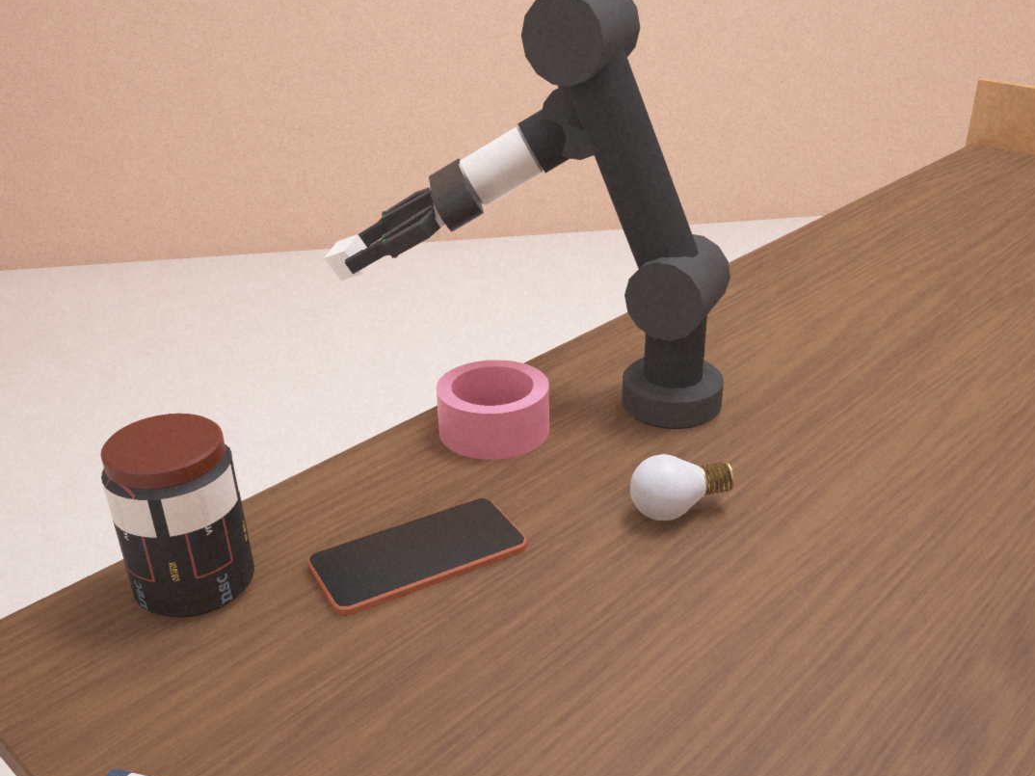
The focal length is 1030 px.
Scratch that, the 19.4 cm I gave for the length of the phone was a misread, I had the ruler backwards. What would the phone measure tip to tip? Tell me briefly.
The span of the phone along its longest direction is 15.9 cm.

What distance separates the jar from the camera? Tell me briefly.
The distance between the lens and the jar is 69.9 cm.

